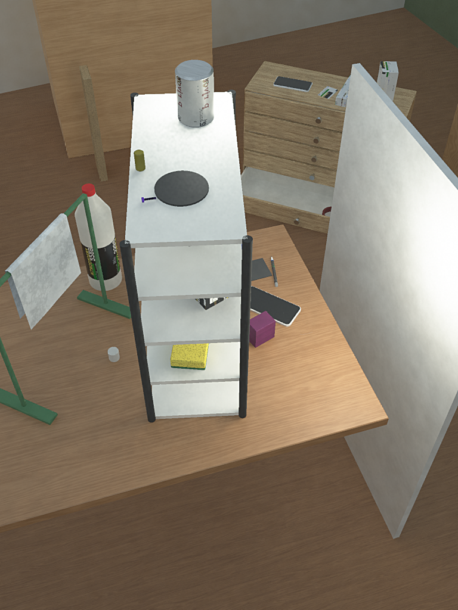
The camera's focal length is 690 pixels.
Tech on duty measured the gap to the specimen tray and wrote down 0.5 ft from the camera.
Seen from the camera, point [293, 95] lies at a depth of 9.6 ft.
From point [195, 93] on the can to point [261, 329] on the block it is 1.9 ft.
